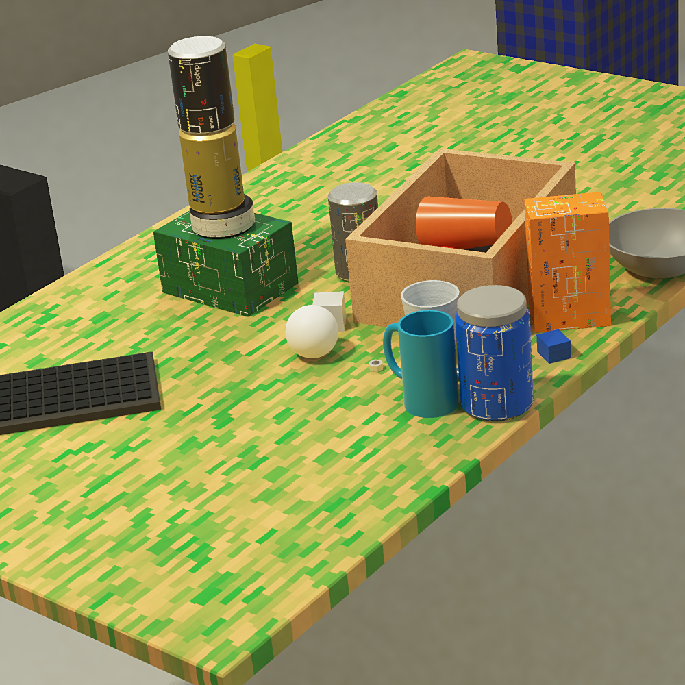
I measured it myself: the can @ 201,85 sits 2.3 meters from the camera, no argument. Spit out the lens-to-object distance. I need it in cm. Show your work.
Depth ≈ 230.0 cm, as given
There's nothing to calculate: the depth is 230.0 cm.
